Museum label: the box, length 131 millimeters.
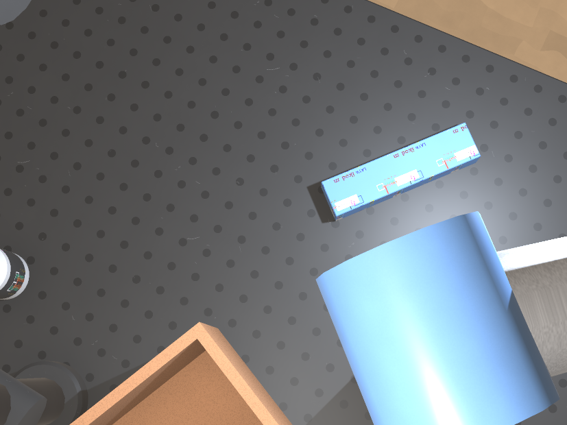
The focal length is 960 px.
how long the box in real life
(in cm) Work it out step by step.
Real span = 13.1 cm (as stated)
Answer: 13.1 cm
